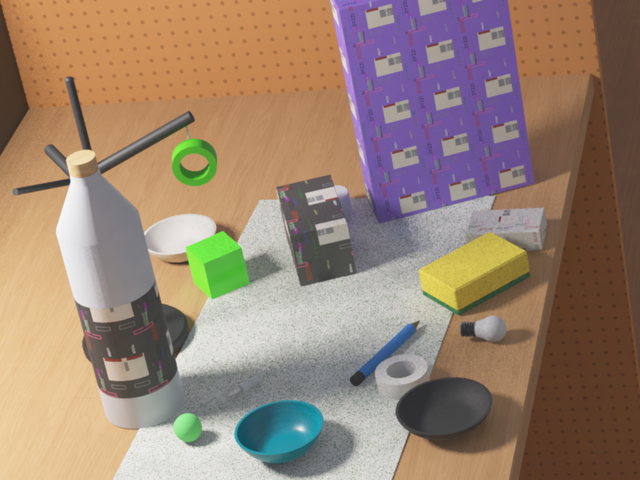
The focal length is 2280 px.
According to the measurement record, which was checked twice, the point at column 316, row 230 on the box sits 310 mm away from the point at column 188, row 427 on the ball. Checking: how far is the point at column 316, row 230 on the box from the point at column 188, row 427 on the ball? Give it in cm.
Straight line: 31 cm.
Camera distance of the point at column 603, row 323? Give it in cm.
It's 302 cm away.
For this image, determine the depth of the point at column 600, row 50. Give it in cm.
It's 431 cm away.
